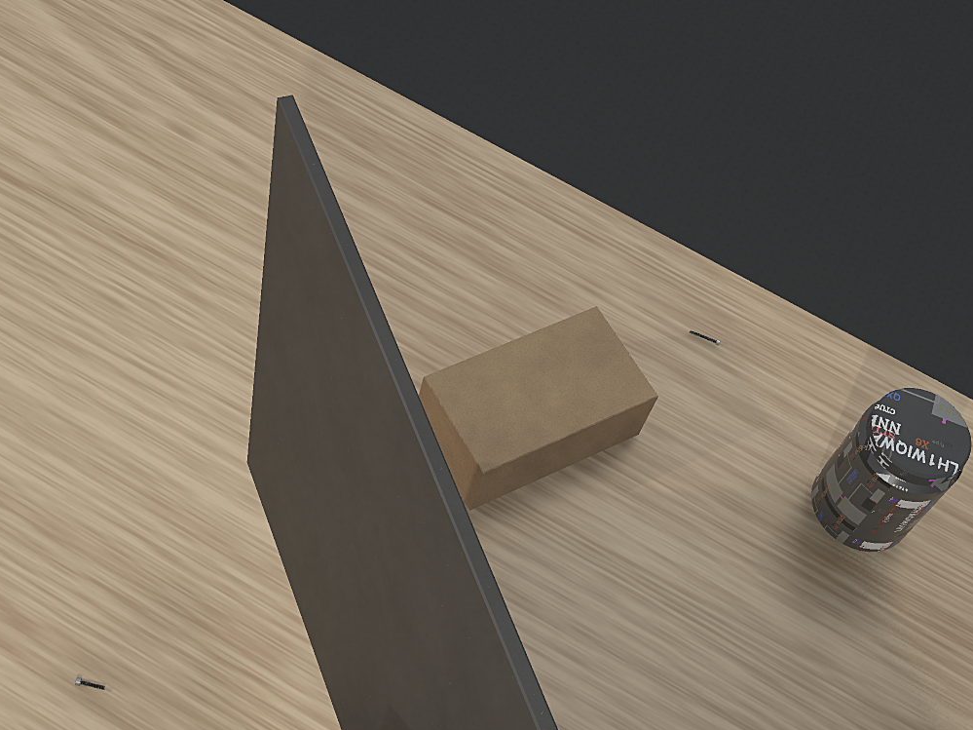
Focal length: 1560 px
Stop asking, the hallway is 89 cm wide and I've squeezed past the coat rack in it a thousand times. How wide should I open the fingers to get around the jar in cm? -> 7.9 cm
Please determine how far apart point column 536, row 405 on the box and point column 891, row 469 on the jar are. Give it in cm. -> 25.9 cm
